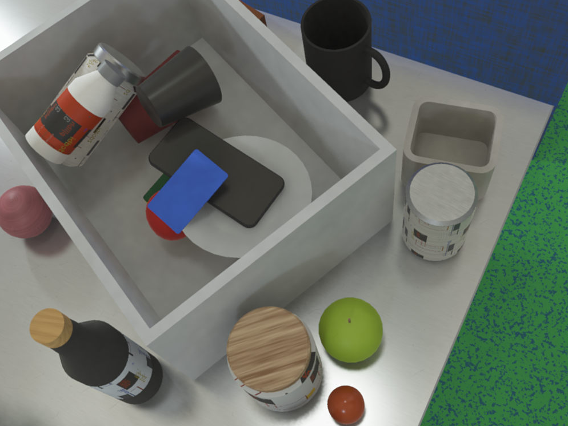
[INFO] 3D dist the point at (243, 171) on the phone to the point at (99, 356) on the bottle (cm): 26.3
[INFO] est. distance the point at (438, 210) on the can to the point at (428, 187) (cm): 2.8
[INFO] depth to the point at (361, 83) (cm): 85.1
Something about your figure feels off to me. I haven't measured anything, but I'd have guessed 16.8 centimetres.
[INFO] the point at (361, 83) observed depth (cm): 85.1
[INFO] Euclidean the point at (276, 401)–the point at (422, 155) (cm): 35.8
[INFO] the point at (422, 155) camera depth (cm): 82.3
